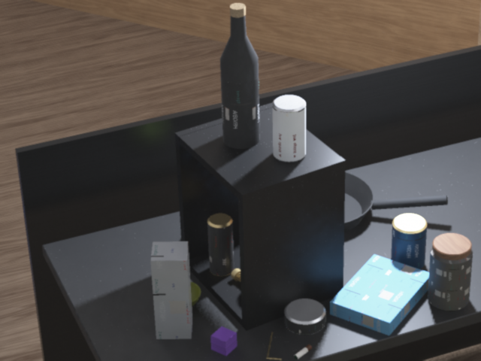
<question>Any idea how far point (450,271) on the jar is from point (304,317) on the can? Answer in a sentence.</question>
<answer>The Euclidean distance from point (450,271) on the jar to point (304,317) on the can measures 0.31 metres.</answer>
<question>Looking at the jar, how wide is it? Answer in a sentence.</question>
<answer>The span of the jar from edge to edge is 0.09 metres.</answer>
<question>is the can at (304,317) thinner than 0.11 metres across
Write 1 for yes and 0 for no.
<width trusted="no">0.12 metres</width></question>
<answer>1</answer>
